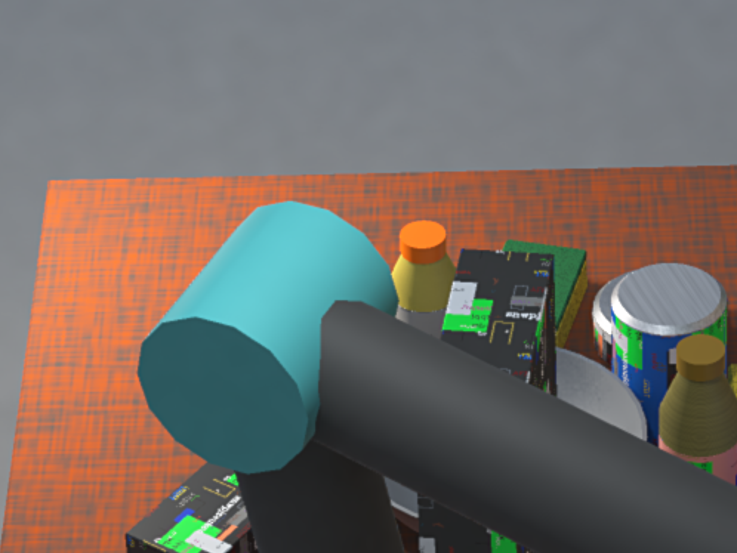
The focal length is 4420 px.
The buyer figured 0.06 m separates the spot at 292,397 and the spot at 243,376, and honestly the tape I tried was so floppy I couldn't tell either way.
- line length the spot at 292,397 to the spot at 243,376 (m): 0.03
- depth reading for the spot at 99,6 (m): 4.61
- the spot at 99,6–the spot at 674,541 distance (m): 2.57
